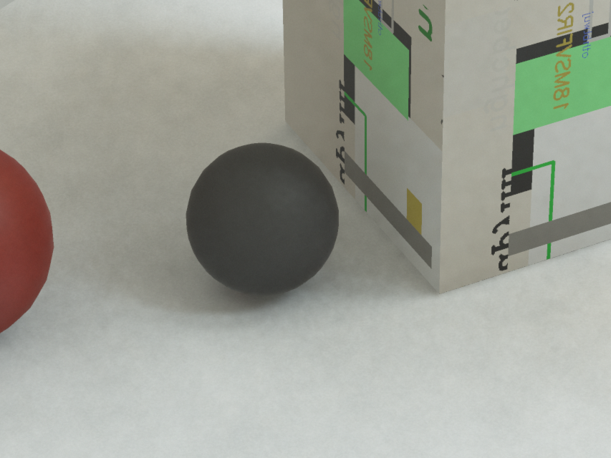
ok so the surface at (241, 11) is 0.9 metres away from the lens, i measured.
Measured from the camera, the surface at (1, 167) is 0.73 metres away.
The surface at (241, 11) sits 0.9 metres from the camera.
